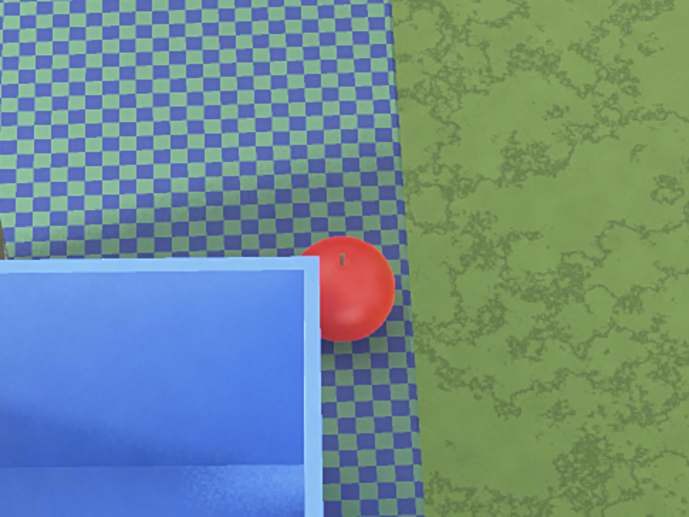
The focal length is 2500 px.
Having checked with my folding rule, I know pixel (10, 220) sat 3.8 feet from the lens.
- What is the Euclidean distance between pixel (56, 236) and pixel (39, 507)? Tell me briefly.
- 0.5 feet
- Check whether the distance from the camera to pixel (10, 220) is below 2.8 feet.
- nope
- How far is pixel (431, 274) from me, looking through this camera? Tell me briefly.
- 5.7 feet.
